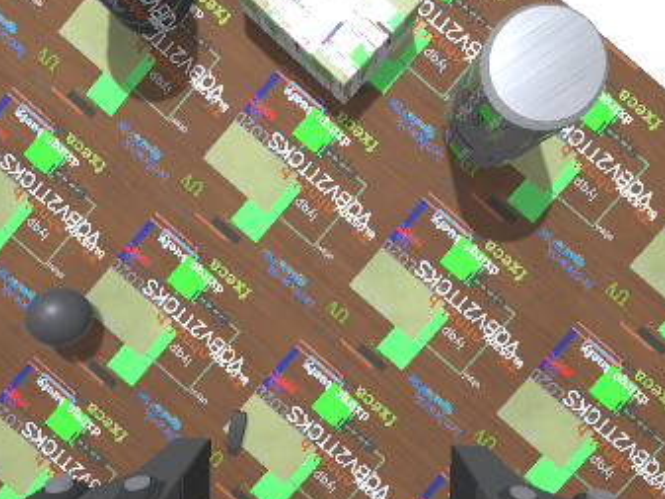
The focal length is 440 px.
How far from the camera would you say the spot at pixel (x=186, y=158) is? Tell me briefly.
The camera is 38 cm from the spot at pixel (x=186, y=158).
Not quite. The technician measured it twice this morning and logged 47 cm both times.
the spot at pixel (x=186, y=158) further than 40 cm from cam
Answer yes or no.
yes
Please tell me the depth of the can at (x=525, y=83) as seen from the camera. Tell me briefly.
32 cm from the camera.
